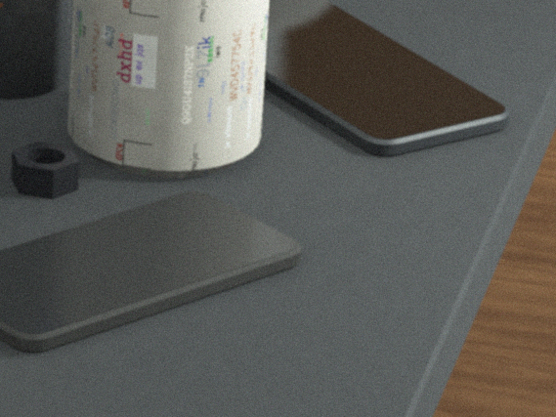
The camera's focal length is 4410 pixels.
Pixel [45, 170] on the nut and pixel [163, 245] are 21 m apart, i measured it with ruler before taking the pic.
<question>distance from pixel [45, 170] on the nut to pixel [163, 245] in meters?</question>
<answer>It looks closer to 0.08 m, so I'd double-check that 21 m.</answer>
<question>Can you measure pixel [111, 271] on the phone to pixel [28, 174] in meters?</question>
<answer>0.09 m</answer>
